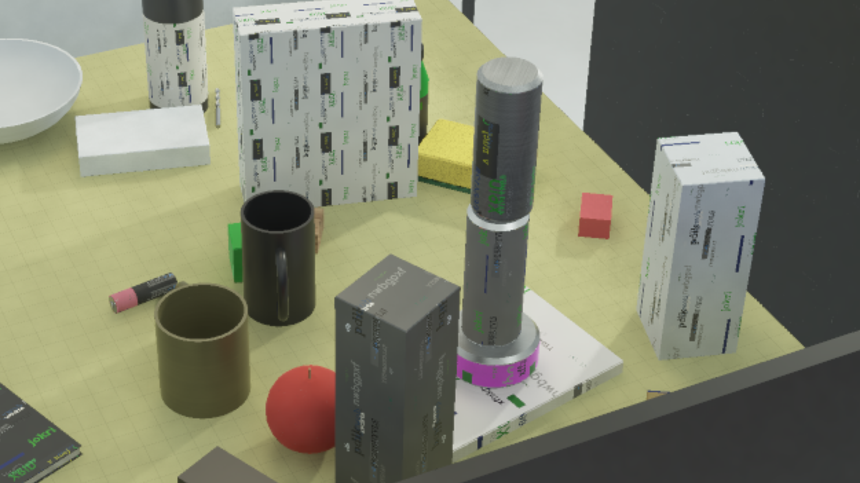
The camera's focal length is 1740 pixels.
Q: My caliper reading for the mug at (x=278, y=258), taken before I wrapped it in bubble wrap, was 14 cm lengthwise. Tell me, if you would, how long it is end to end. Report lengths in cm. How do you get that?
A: Real size = 14.0 cm (given)
Answer: 14.0 cm
